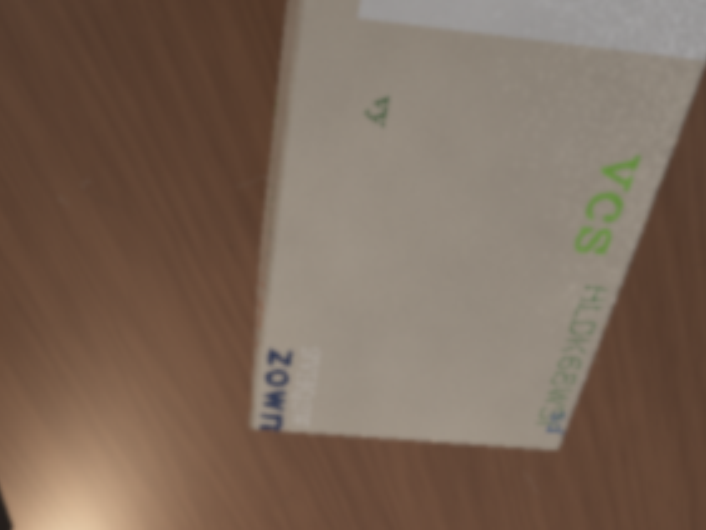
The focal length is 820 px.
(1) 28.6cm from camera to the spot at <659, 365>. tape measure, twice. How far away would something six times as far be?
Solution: Going by the figure you gave, it's 171.6cm.
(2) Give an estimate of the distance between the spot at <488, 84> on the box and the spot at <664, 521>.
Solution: 25cm
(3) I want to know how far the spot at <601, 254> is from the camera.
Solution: The camera is 16.5cm from the spot at <601, 254>.
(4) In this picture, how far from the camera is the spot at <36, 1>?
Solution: The camera is 20.4cm from the spot at <36, 1>.
